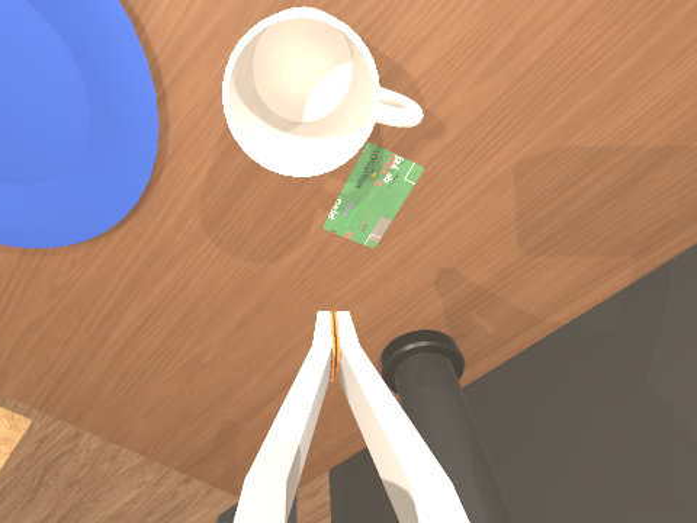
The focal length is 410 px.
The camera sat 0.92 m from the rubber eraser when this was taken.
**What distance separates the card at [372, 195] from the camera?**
0.355 m

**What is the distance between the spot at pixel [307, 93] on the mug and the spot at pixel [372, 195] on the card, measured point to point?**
0.101 m

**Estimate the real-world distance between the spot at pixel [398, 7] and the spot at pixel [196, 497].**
2.633 m

